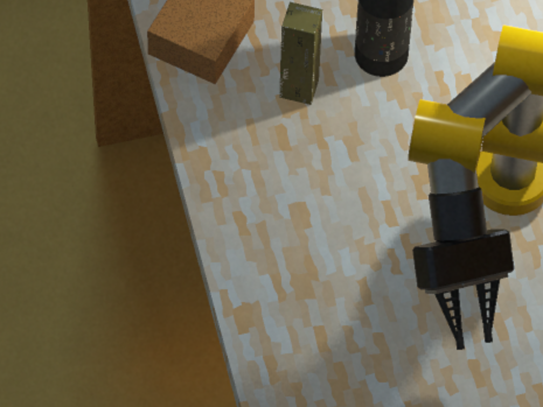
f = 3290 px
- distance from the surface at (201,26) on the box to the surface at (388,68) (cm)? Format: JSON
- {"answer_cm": 27}
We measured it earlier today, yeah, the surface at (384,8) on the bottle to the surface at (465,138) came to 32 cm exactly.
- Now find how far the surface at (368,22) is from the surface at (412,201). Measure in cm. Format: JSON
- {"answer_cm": 27}
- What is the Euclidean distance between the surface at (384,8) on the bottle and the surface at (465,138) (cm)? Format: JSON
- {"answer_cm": 32}
